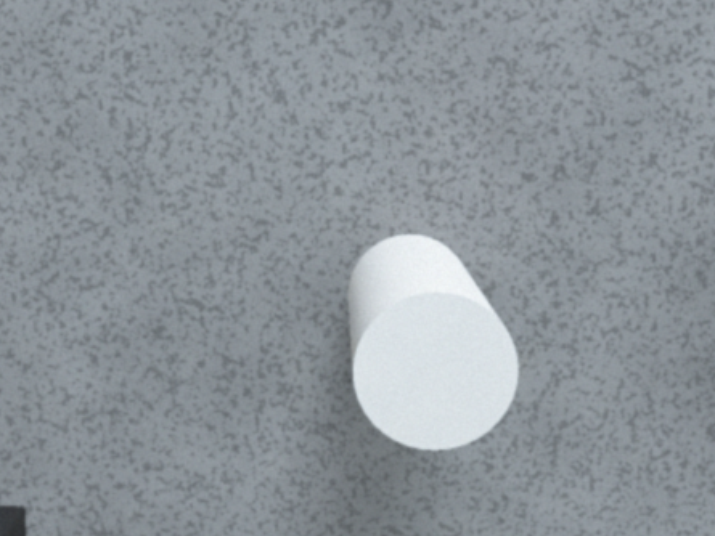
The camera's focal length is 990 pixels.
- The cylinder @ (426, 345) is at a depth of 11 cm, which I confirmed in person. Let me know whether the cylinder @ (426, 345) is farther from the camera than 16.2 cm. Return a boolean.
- false
